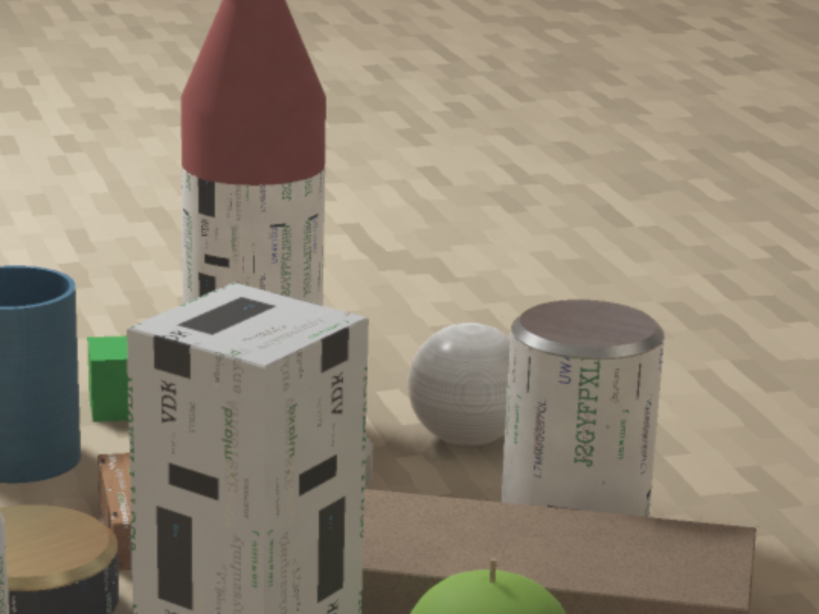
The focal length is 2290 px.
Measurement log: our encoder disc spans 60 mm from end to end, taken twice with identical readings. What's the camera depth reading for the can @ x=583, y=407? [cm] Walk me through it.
Physical size ≈ 7.3 cm
Opposite edges: (506, 398), (658, 411)
Size in pixels = √((658 − 506)² + (411 − 398)²) = 153 px
Distance = focal length × physical size / size in pixels = 2290 × 7.3 / 153 = 109.3 cm
